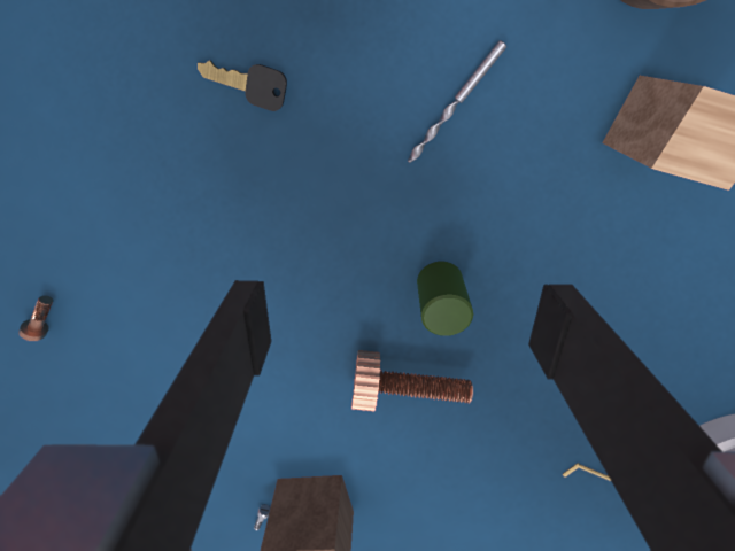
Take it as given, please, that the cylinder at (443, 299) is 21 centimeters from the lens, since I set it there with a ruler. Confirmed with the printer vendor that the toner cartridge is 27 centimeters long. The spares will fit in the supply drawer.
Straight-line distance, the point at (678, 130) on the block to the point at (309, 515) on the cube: 36 centimeters.
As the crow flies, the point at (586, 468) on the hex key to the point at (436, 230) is 26 centimeters.
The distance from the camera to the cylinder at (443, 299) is 21 centimeters.
